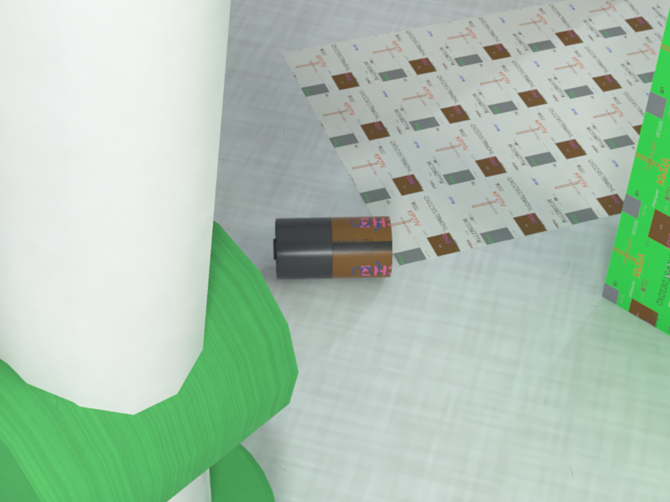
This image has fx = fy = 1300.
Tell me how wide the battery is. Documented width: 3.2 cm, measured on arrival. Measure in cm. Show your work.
True size ~ 3.2 cm (your figure)
There's nothing to calculate: the width is 3.2 cm.
